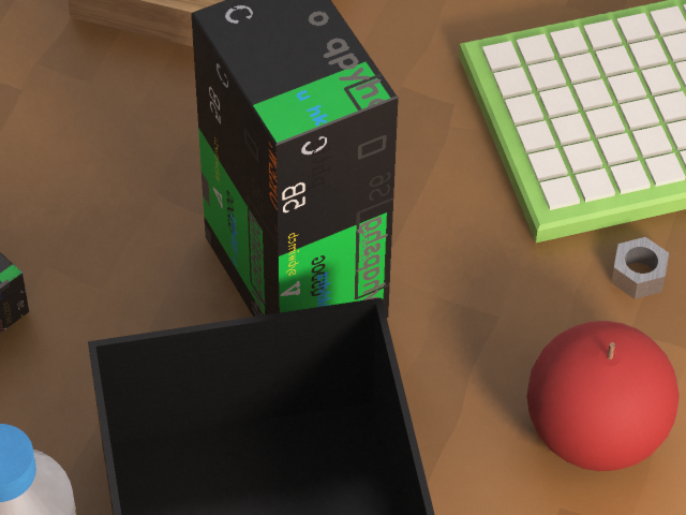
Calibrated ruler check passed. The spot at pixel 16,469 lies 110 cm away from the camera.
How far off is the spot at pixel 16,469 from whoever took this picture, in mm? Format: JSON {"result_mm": 1100}
